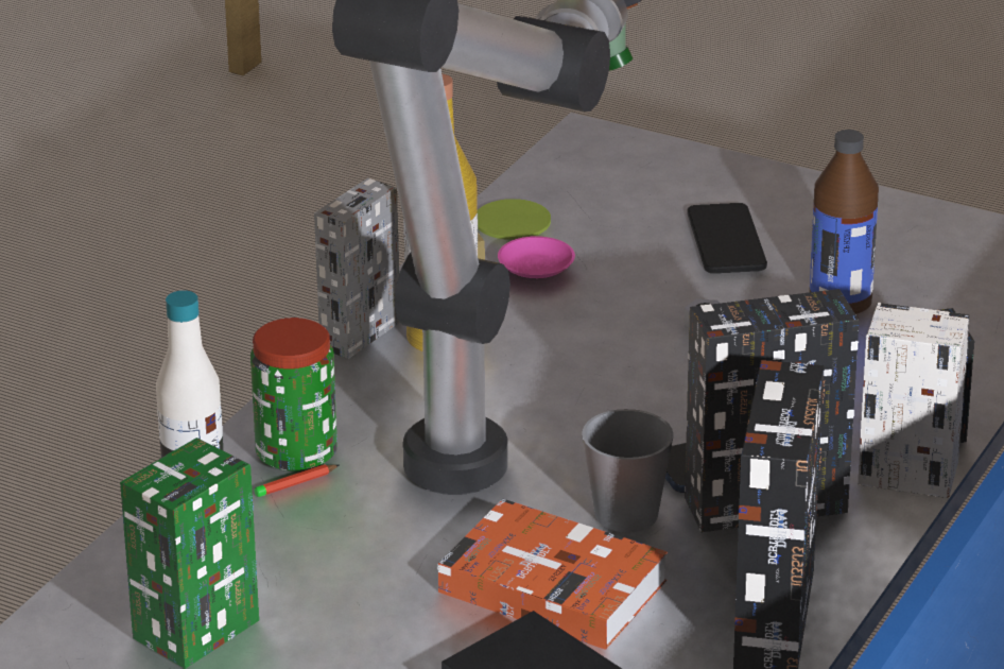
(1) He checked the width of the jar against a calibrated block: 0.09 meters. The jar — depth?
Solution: 3.33 meters.
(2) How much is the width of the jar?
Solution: 0.09 meters.
